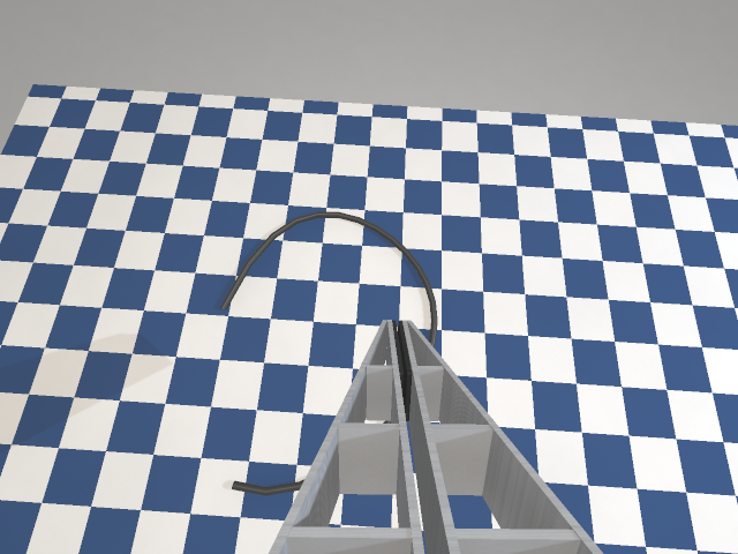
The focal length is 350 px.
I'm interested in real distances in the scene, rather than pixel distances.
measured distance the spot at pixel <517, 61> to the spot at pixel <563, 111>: 233 millimetres
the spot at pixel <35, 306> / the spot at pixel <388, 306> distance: 200 millimetres
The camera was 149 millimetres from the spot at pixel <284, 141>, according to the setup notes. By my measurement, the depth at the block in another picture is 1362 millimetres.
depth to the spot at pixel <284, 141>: 149 millimetres
